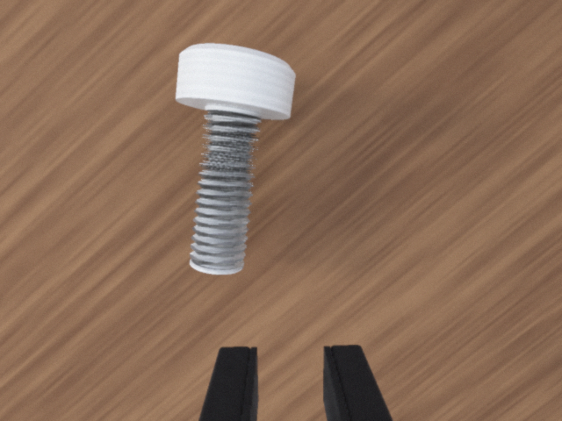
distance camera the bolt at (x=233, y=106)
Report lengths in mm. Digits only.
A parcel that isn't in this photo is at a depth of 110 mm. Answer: 108
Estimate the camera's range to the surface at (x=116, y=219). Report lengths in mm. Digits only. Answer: 141
